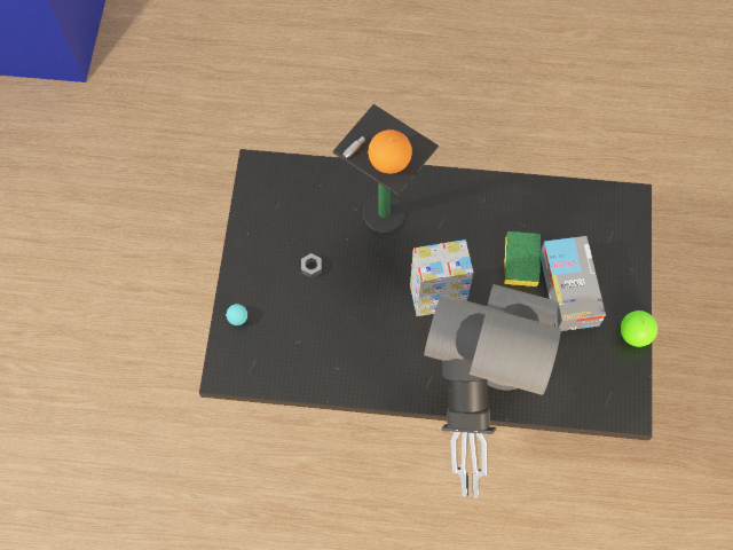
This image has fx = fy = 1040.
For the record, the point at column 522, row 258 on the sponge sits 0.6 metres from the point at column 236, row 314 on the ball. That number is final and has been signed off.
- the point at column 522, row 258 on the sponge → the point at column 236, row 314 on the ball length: 0.6 metres
